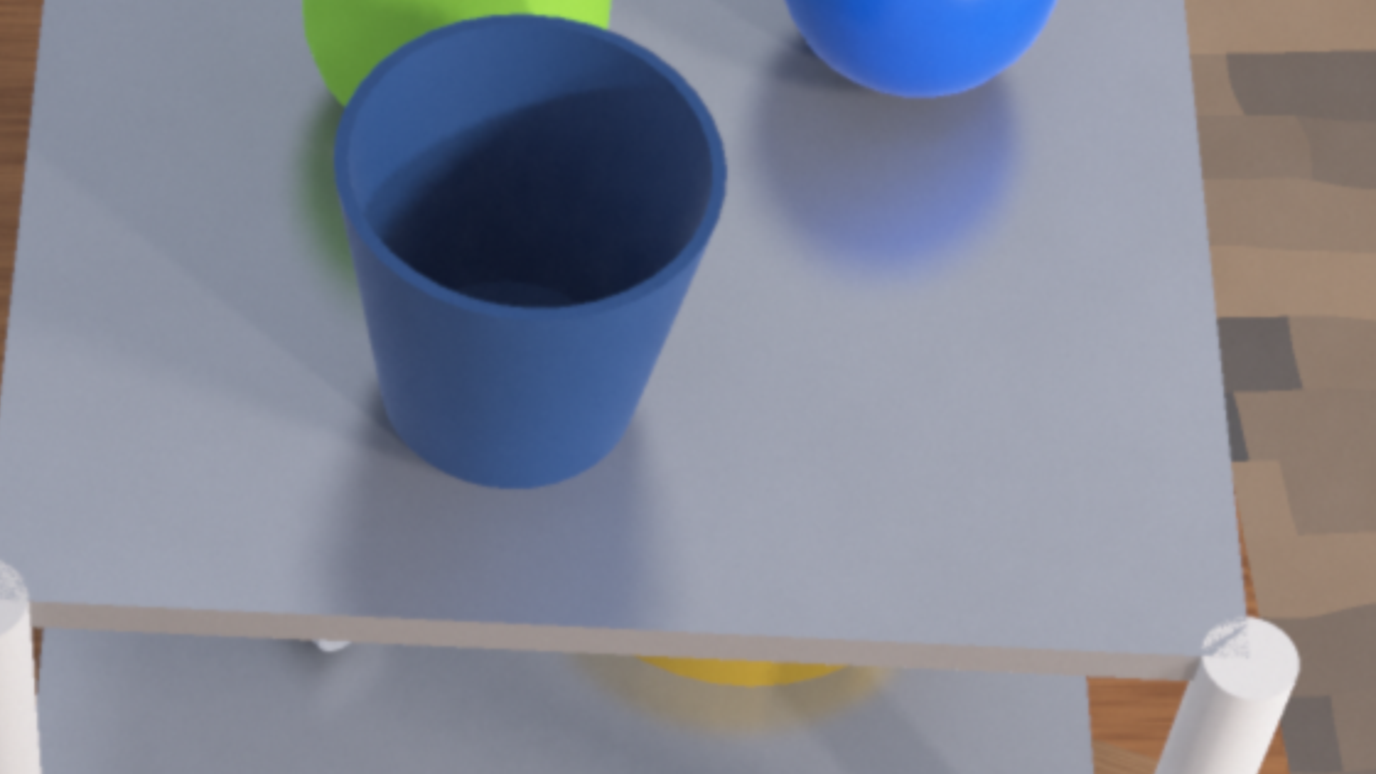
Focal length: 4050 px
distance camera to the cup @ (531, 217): 90 centimeters
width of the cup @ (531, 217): 7.7 centimeters
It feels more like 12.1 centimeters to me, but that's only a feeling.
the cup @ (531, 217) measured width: 7.7 centimeters
